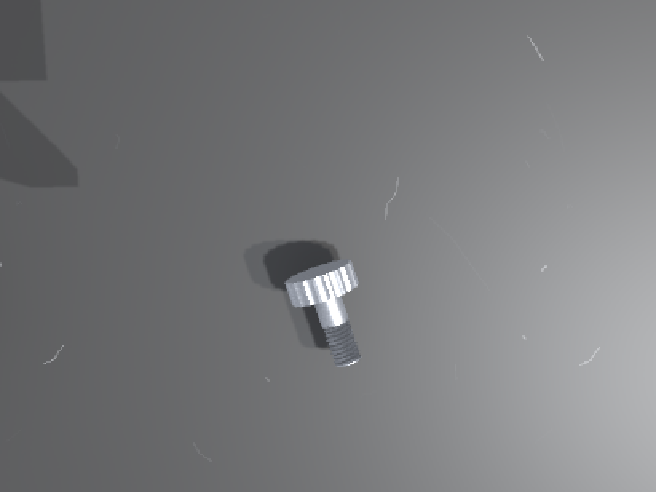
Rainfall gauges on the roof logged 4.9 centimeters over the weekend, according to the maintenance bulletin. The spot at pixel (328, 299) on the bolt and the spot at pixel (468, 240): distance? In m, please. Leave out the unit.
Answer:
0.046
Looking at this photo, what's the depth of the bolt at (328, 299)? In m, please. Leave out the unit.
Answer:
0.236
